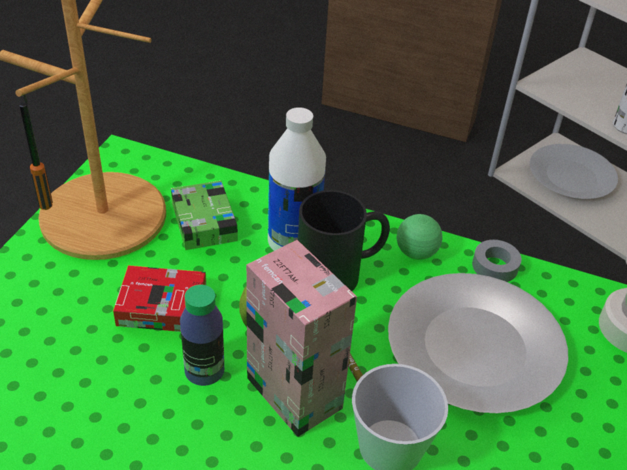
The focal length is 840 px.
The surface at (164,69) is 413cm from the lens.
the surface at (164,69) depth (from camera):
413cm
